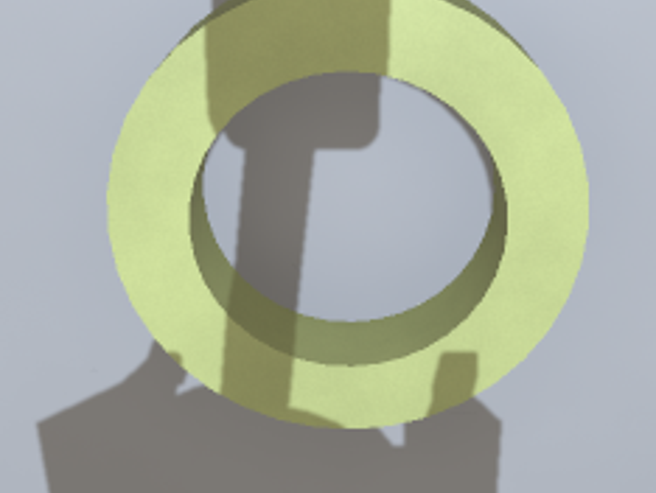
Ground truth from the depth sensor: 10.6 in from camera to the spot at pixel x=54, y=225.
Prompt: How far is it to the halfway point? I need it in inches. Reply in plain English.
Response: That would be 5.3 in.

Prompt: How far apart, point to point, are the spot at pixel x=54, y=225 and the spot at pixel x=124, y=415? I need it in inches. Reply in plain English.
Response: 2.6 in

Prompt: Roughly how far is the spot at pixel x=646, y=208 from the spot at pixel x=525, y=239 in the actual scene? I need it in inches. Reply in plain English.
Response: It comes to 1.8 in.

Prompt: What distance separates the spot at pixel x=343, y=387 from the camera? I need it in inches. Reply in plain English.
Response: The camera is 10.2 in from the spot at pixel x=343, y=387.

